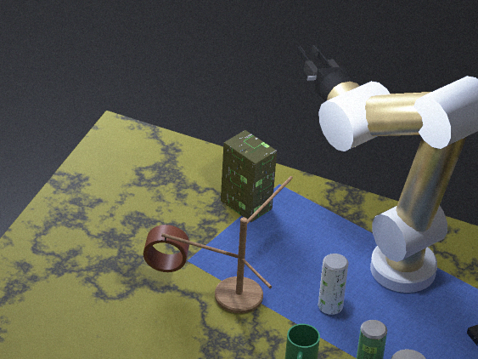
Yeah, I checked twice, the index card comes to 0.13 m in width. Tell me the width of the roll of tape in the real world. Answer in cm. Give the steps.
Distance ≈ 329.3 cm
Edges: (145, 243), (187, 253)
Span in pixels = √((187 - 145)² + (253 - 243)²) = 43 px
Focal length ≈ 1580 px
Physical span = distance × span in pixels / focal length = 329.3 × 43 / 1580 = 9.0 cm
